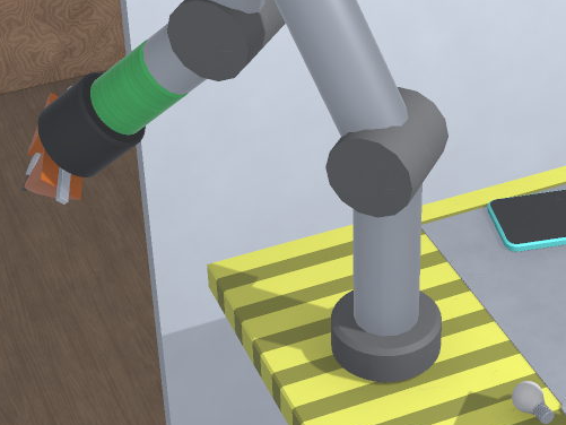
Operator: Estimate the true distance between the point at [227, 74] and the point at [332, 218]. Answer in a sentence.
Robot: I get 42.6 cm.
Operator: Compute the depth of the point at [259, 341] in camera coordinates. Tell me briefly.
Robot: 123.4 cm from the camera.
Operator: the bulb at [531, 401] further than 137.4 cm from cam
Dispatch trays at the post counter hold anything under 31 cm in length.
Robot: no
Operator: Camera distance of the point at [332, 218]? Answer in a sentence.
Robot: It's roughly 153.4 cm from the lens.
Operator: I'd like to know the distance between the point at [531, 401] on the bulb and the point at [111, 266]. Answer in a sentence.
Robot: The distance is about 137.1 cm.
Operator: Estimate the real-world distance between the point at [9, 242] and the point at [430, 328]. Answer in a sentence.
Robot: It's about 141.7 cm.
